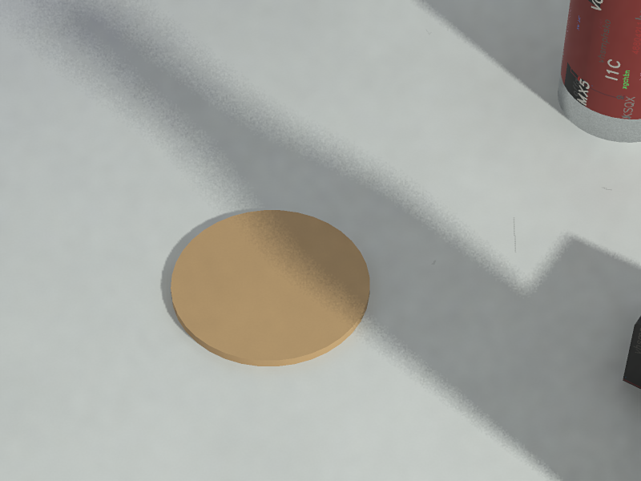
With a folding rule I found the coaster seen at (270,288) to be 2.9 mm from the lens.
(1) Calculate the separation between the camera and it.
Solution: It looks closer to 758 mm, so I'd double-check that 2.9 mm.
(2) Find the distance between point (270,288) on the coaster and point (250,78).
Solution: ~137 mm.
